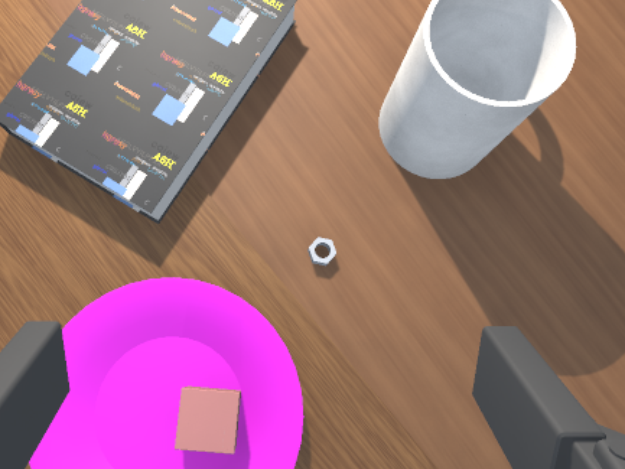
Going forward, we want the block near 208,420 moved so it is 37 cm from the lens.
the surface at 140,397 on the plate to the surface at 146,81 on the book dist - 20 cm
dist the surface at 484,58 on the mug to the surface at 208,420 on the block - 28 cm
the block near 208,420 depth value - 30 cm
